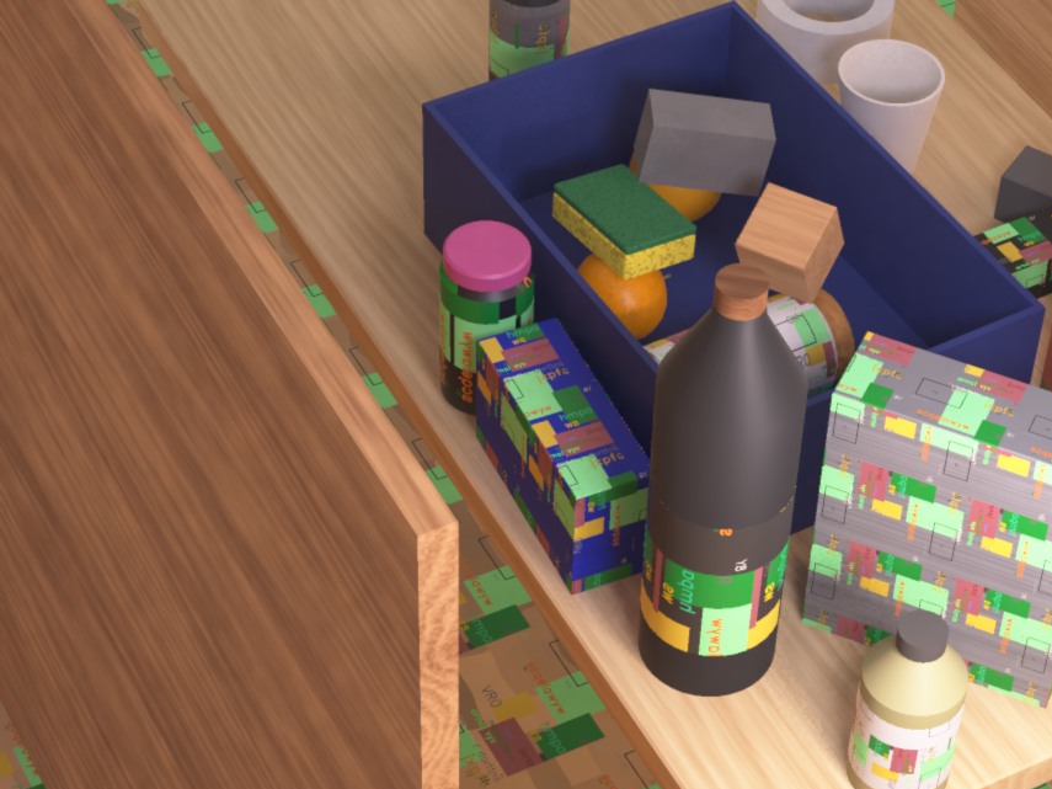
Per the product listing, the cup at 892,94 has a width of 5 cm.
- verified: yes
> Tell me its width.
5 cm
